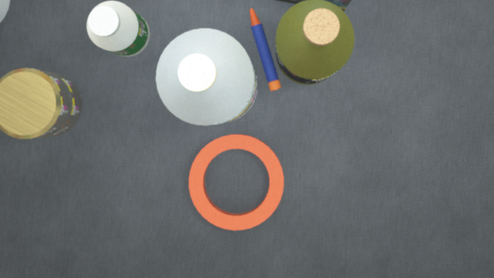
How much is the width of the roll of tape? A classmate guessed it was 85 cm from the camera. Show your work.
Depth ≈ 99.3 cm
Endpoints: (189, 181), (283, 181)
Size in pixels = 283 - 189 = 94 px
Focal length ≈ 870 px
Physical size = depth * size in pixels / focal length = 99.3 * 94 / 870 = 10.7 cm
